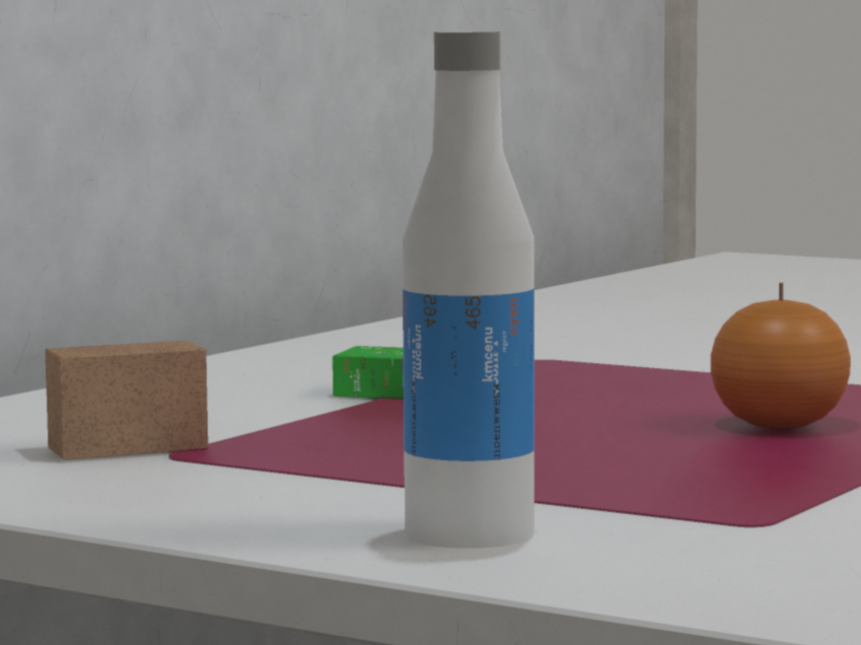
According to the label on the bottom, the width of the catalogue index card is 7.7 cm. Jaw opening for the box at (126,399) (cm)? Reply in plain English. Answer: 6.1 cm wide.
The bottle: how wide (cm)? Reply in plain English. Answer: 5.9 cm
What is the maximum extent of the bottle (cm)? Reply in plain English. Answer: About 23.2 cm, I think.
